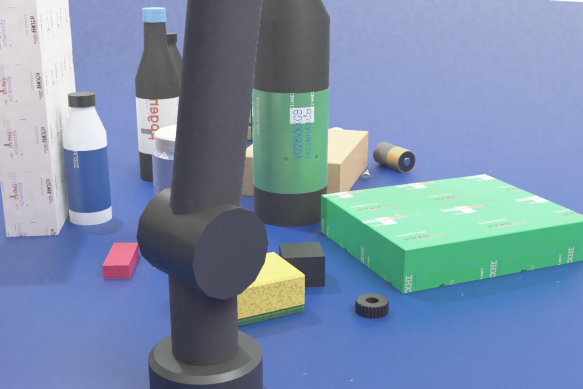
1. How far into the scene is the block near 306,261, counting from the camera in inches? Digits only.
28.3
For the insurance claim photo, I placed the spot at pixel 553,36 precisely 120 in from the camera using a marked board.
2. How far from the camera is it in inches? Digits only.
120
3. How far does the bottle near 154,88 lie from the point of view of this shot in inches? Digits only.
41.4
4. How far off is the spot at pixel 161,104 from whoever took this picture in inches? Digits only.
41.7
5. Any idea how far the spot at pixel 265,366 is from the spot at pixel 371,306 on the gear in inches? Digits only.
5
